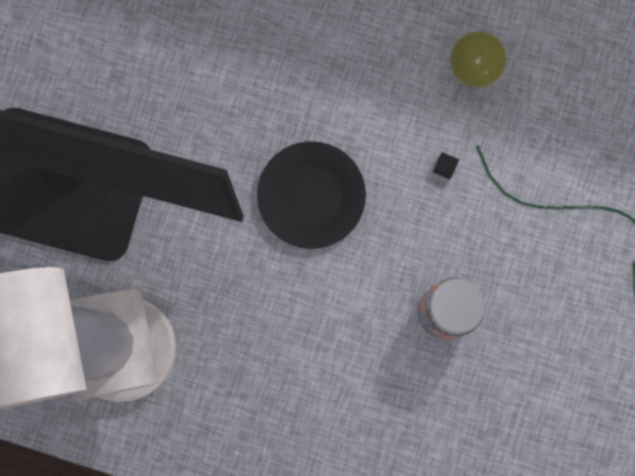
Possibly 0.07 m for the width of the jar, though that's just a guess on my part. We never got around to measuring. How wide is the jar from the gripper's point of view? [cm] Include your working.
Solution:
Depth ≈ 144.9 cm
Edges: (442, 281), (460, 336)
Size in the image = √((460 - 442)² + (336 - 281)²) = 58 px
Focal length ≈ 1180 px
Real size = depth · size in the image / focal length = 144.9 · 58 / 1180 = 7.1 cm
